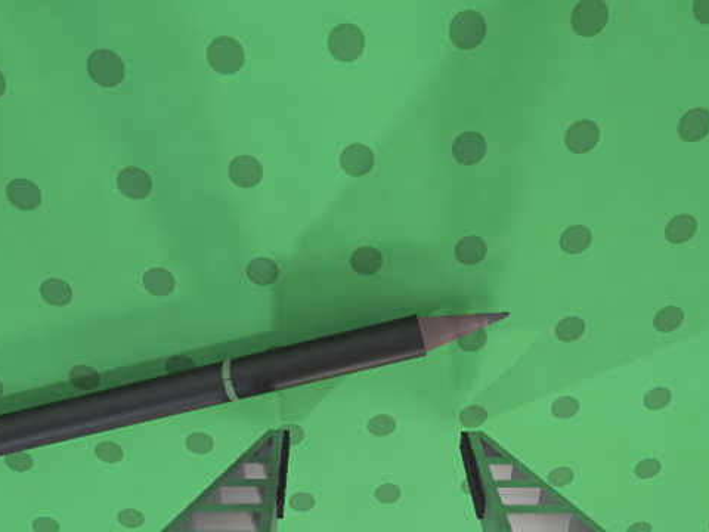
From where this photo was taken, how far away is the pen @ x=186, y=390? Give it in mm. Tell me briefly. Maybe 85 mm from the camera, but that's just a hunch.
Roughly 139 mm from the viewpoint.
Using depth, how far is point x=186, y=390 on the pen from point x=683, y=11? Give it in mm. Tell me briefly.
Just about 120 mm.
